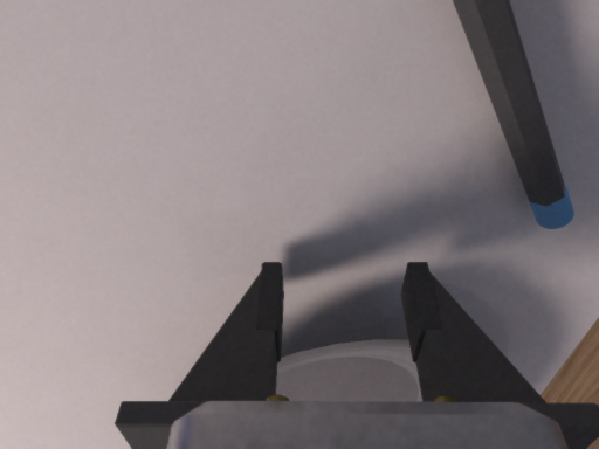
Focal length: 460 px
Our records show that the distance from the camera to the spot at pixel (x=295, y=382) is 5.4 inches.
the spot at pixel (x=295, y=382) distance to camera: 5.4 inches.
